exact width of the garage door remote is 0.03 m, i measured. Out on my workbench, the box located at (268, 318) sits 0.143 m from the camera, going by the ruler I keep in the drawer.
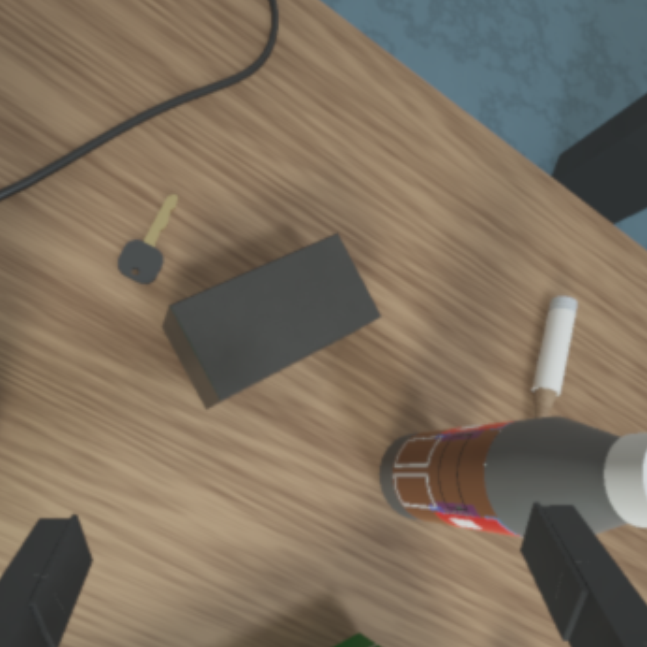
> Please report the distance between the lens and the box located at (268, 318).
0.143 m.
